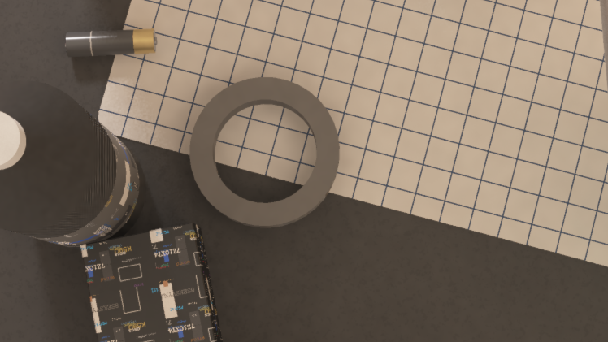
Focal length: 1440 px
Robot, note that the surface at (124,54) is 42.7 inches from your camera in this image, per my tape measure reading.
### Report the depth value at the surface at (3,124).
The surface at (3,124) sits 30.2 inches from the camera.

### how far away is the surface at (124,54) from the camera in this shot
The camera depth at the surface at (124,54) is 42.7 inches.

